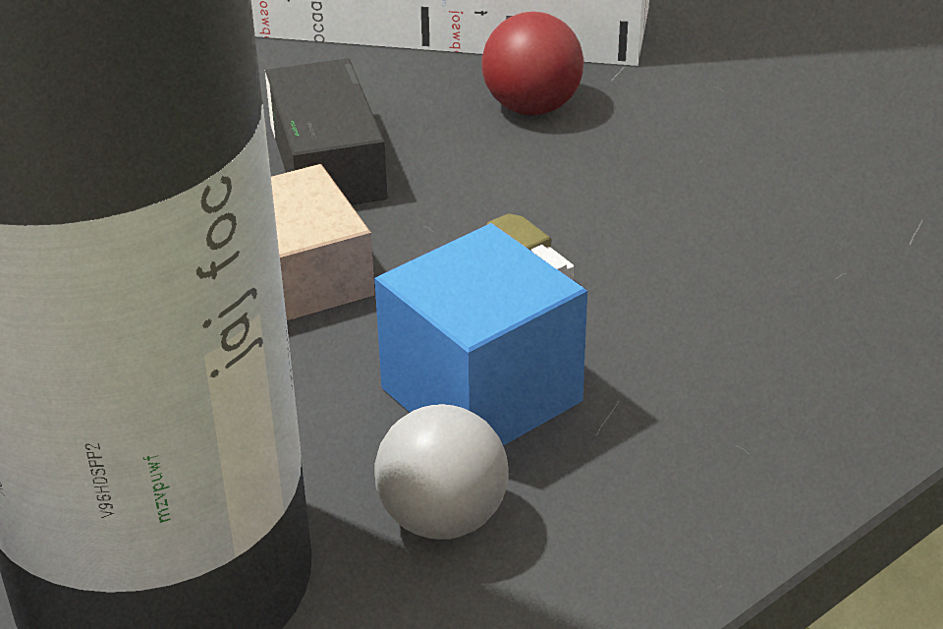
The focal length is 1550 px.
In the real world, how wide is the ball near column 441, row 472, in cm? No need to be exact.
approximately 4 centimeters

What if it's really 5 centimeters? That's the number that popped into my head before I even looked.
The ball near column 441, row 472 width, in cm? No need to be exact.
approximately 4 centimeters

